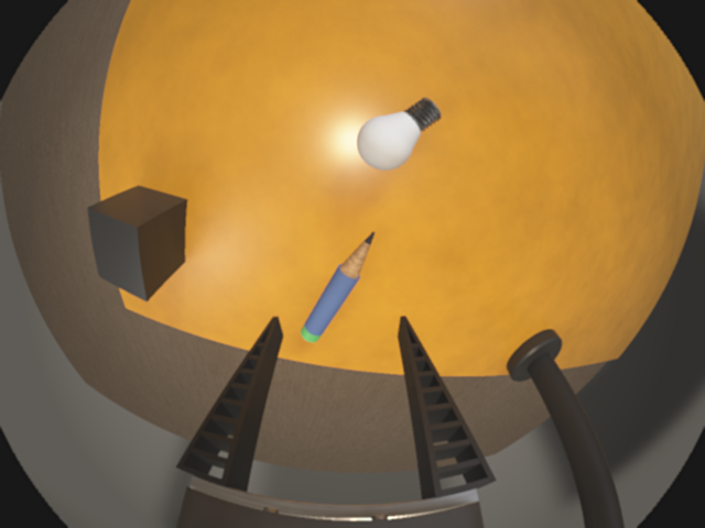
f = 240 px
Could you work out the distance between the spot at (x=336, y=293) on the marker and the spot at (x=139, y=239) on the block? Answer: I'd say 13.9 cm.
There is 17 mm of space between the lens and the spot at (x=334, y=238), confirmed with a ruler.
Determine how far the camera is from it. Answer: It looks closer to 17 cm, so I'd double-check that 17 mm.
